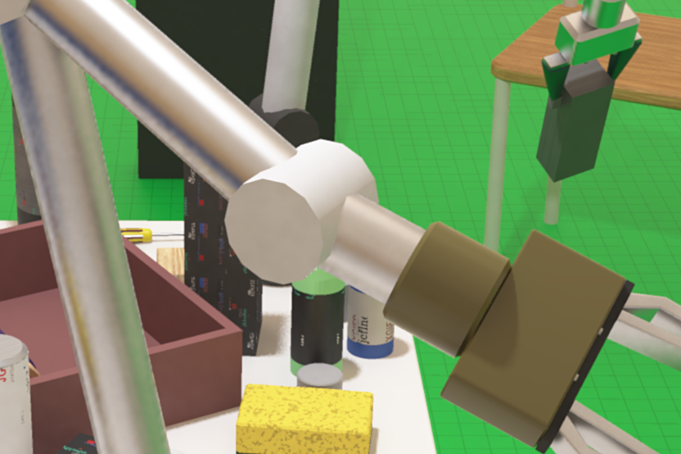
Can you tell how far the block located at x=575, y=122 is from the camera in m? 2
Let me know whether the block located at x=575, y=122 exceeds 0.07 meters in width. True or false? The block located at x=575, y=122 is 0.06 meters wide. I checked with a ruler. false
